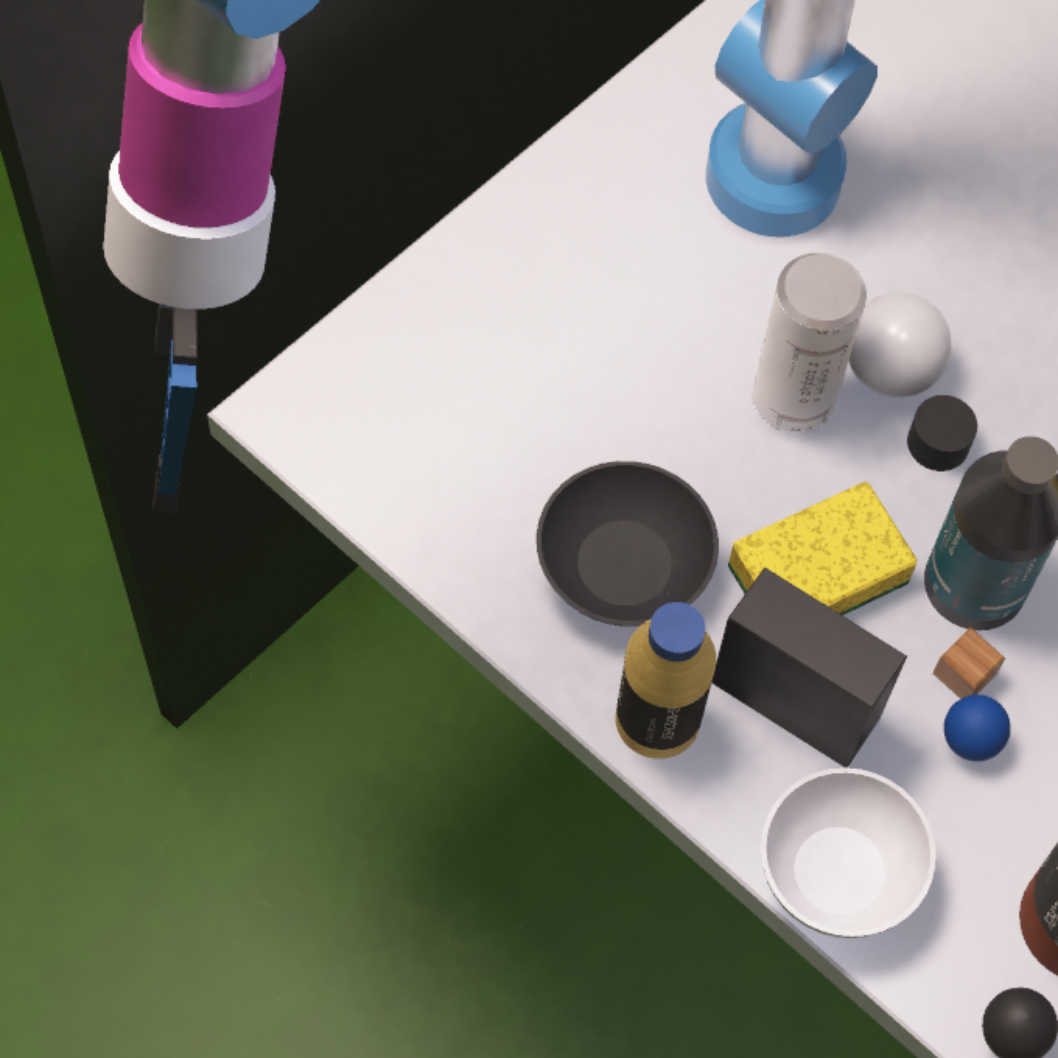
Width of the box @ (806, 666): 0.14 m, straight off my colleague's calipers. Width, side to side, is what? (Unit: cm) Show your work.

True size: about 14.0 cm (your figure)
No estimate is needed, so the answer is 14.0 cm.
